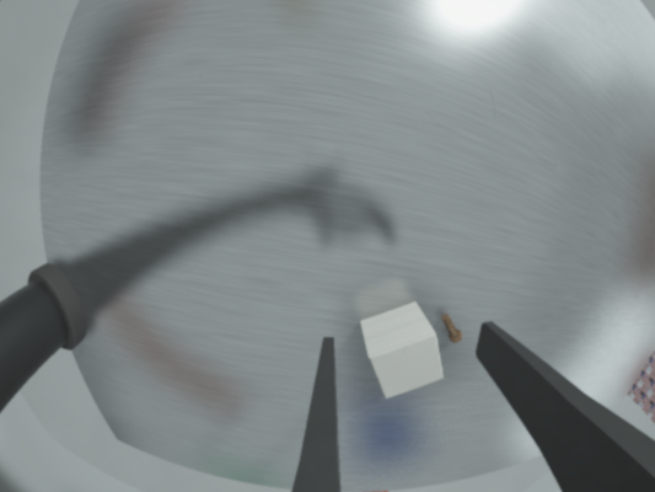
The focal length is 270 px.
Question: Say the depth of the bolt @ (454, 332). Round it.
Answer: Looks like 17 cm.

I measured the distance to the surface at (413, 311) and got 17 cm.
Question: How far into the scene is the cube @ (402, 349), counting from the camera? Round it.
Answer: Depth: 14 cm.

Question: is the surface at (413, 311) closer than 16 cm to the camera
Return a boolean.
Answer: False

